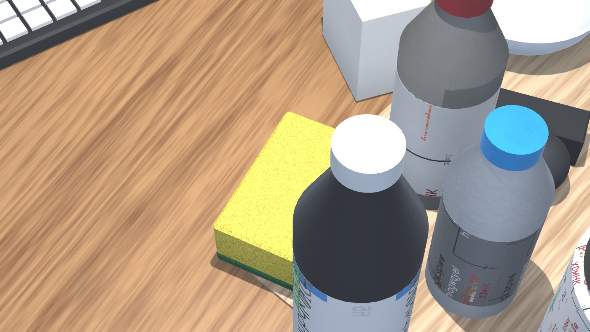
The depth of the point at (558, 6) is 27 in.
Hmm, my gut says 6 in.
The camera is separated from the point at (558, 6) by 27 in.
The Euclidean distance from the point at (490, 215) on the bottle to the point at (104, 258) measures 9 in.
